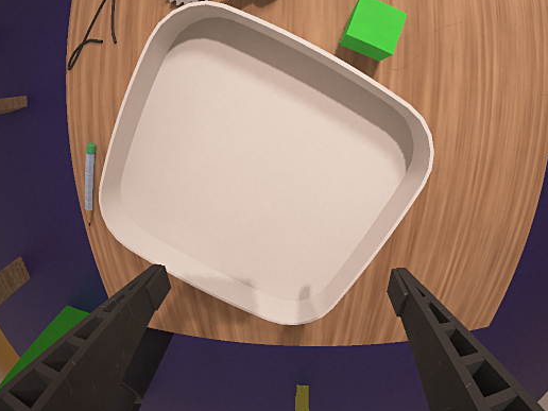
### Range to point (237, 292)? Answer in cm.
24.5

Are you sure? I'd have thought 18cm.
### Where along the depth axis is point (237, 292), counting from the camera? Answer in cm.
24.5

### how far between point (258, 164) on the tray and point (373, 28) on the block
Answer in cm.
13.4

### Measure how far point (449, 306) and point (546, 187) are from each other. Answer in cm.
163.4

